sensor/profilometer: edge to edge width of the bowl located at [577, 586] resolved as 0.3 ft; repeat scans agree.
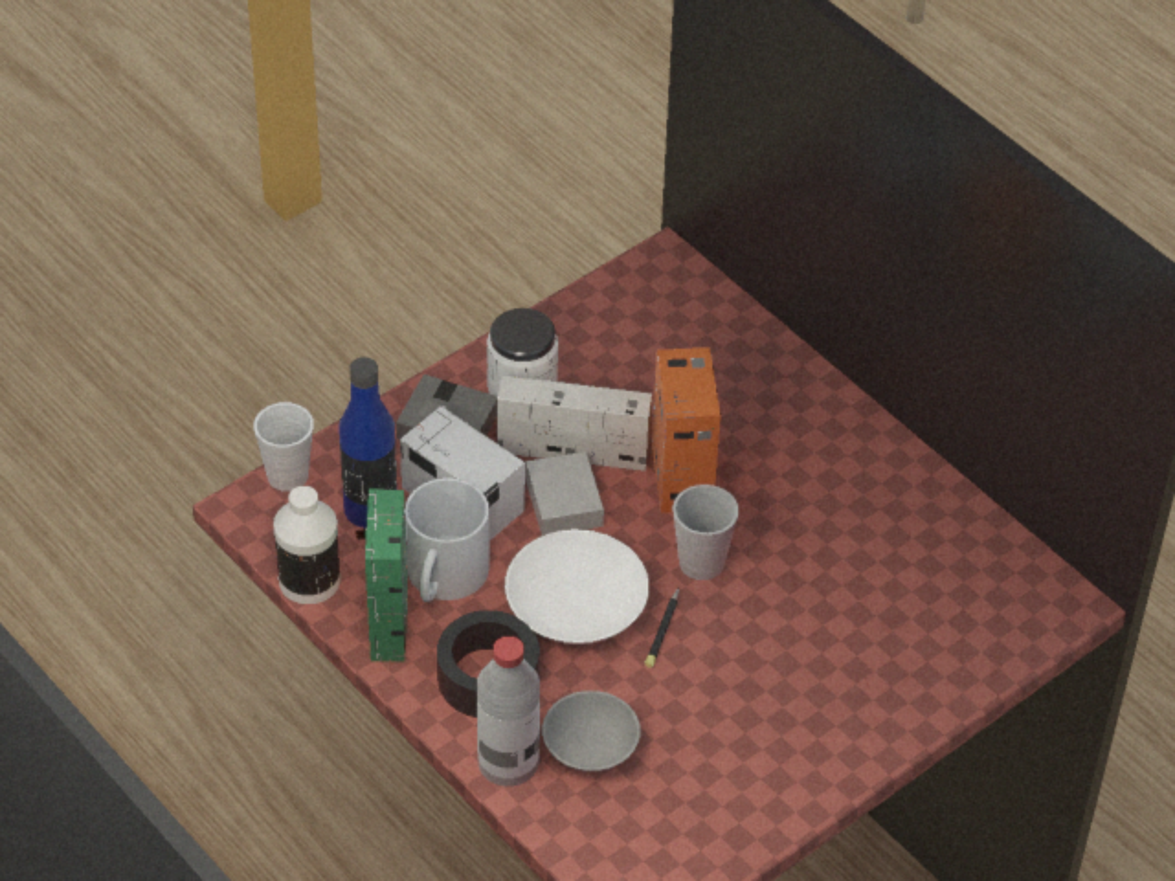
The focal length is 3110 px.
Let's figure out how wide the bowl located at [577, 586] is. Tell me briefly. For the bowl located at [577, 586], the width is 0.3 ft.
